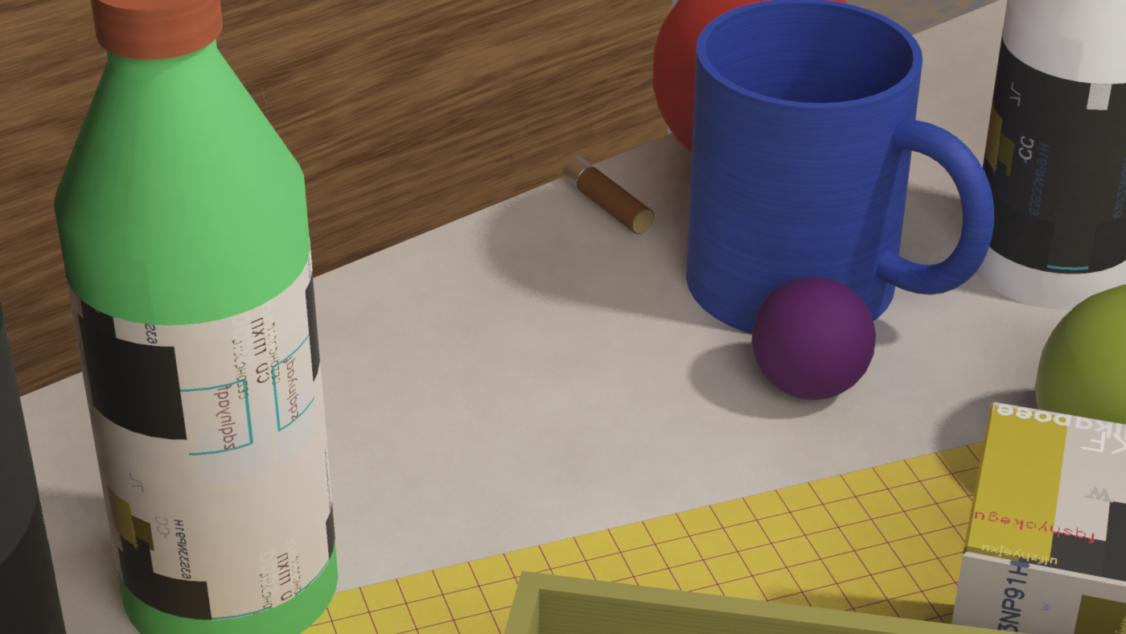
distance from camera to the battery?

0.747 meters

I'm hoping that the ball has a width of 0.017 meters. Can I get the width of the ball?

0.039 meters

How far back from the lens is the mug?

0.648 meters

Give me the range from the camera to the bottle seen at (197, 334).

0.503 meters

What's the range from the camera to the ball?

0.638 meters

